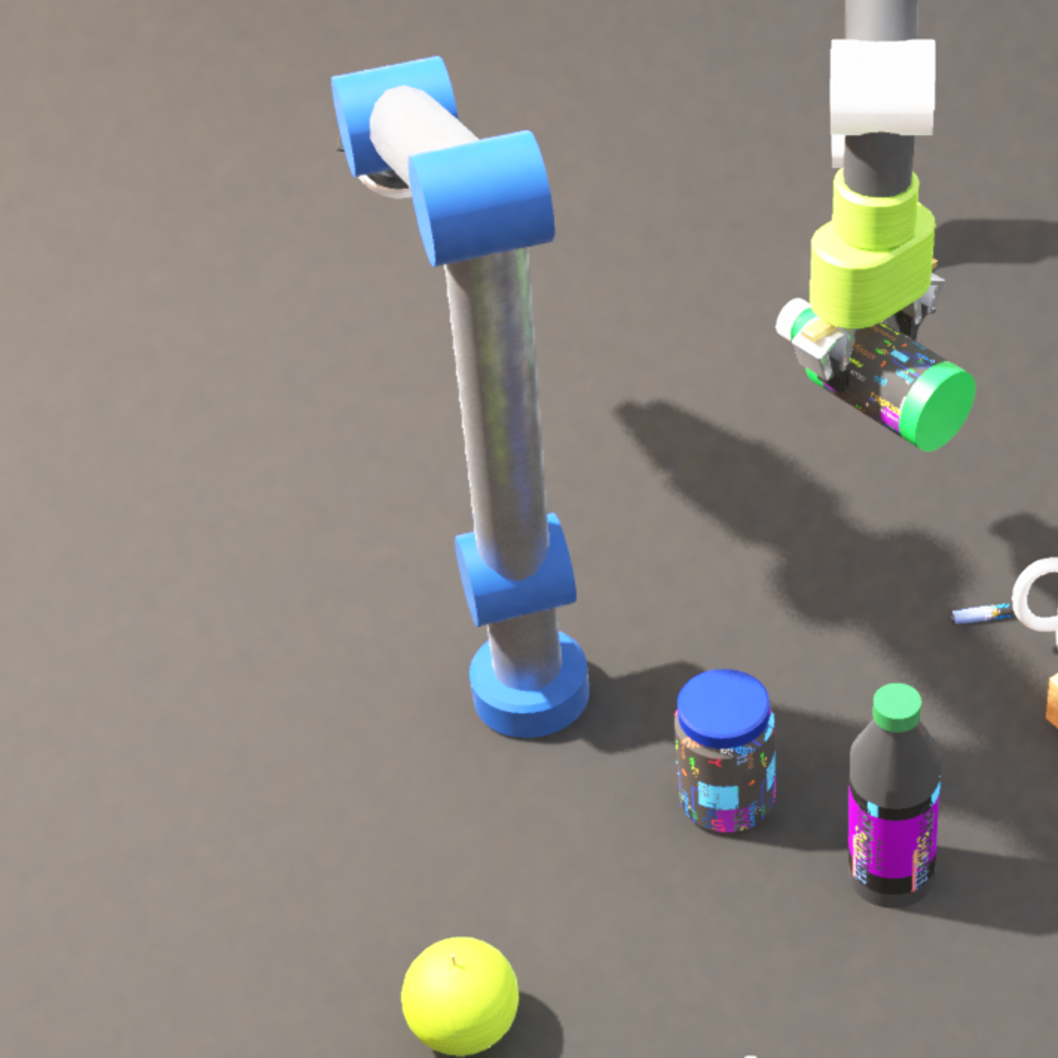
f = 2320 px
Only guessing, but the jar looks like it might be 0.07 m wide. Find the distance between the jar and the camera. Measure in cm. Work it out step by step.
Real span ~ 6.5 cm
Edges: (677, 752), (773, 748)
Apparent span = sqrt((773 - 677)**2 + (752 - 748)**2) = 96 px
Depth = focal length * real span / apparent span = 2320 * 6.5 / 96 = 157.1 cm
